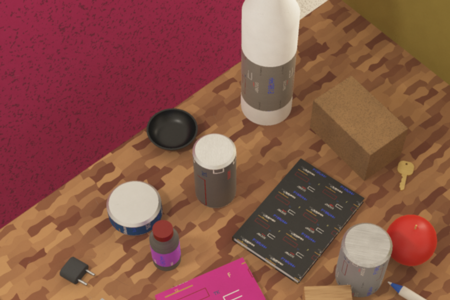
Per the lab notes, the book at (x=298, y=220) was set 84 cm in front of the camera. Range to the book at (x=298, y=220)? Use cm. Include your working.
Distance ≈ 84.0 cm (given)
Answer: 84.0 cm
